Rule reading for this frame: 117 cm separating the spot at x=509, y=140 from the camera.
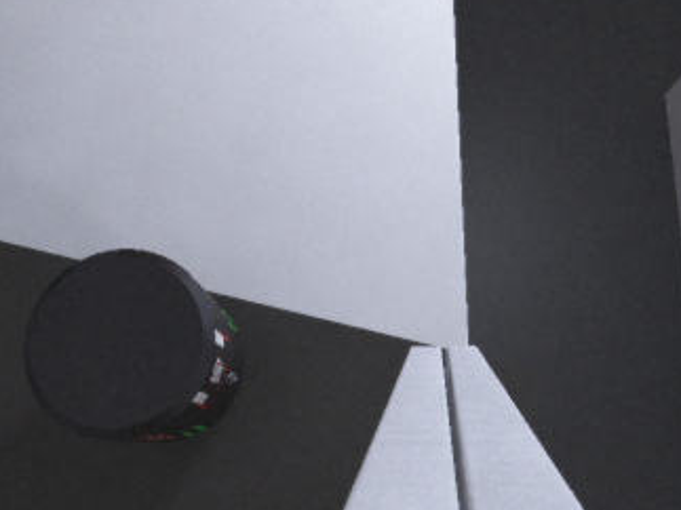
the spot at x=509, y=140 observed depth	117 cm
